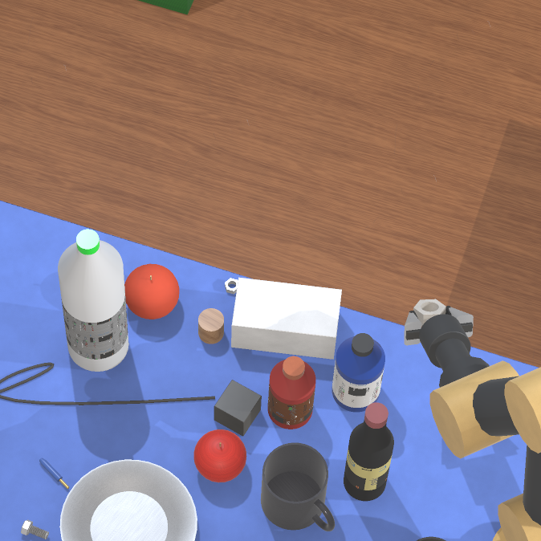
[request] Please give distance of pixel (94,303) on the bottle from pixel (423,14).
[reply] 1.58 metres.
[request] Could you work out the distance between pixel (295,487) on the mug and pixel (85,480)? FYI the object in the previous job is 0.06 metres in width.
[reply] 0.29 metres.
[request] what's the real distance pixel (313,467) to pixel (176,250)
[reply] 1.09 metres.
